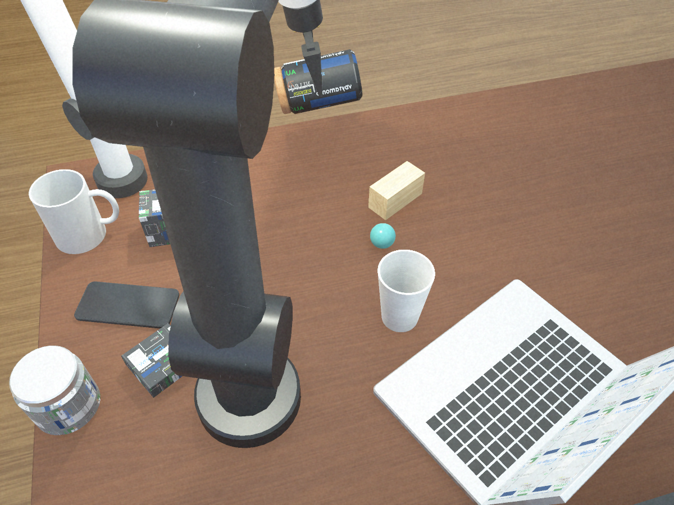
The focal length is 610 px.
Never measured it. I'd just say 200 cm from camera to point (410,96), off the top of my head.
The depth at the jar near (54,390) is 75.3 cm.
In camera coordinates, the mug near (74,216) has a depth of 95.9 cm.
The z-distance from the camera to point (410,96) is 252.3 cm.
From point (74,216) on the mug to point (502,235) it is 70.7 cm.
